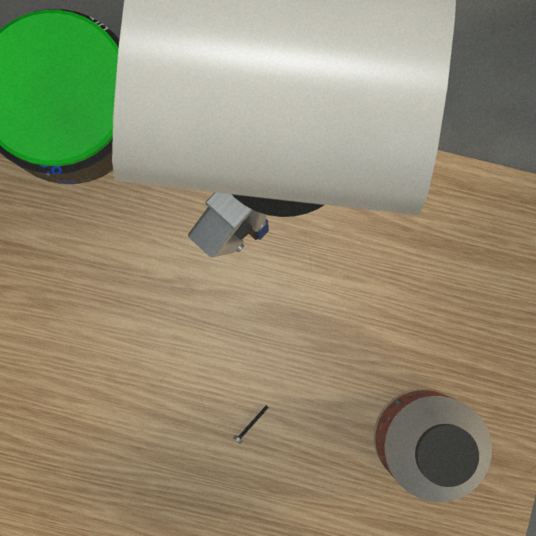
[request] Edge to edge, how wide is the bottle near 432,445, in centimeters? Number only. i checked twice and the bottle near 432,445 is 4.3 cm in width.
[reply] 4.3
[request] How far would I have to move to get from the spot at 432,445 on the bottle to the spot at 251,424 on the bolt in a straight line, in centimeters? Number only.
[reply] 12.7
